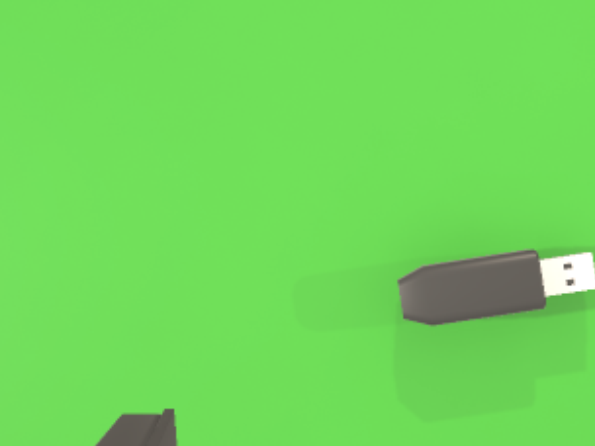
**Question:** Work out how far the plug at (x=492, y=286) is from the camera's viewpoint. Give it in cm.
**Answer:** 17.4 centimeters

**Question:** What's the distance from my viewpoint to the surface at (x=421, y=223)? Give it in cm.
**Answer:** 19 centimeters

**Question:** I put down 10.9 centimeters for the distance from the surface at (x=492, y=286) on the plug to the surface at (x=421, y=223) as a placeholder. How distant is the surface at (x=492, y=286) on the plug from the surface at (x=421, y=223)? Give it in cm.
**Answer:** 2.4 centimeters

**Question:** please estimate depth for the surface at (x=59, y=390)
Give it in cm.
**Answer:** 20 centimeters

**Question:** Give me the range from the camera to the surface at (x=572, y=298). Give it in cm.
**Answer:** 18.5 centimeters

